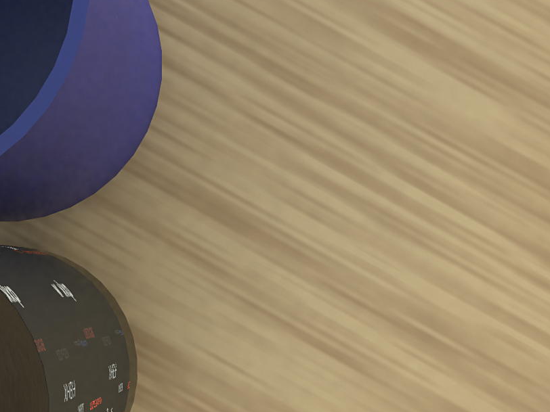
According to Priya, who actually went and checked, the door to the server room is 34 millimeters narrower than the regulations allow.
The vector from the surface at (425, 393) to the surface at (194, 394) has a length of 60 millimeters.
